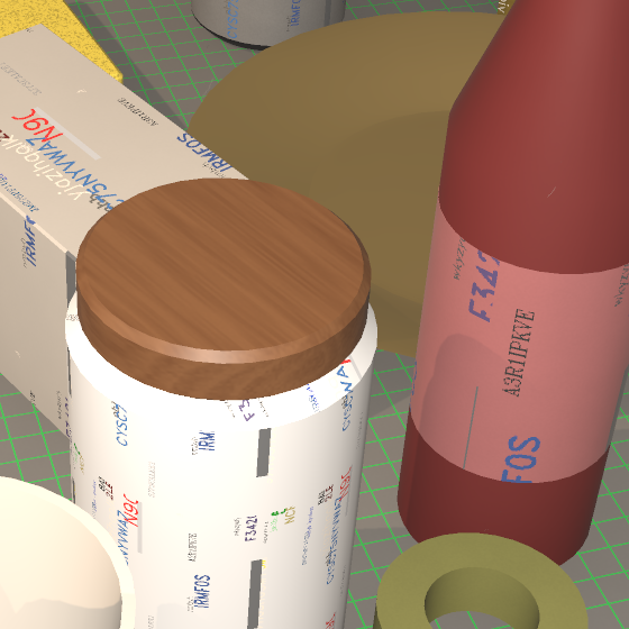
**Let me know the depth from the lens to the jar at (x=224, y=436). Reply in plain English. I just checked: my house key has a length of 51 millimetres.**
Around 403 millimetres.

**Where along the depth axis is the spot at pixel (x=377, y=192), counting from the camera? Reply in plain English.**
About 668 millimetres.

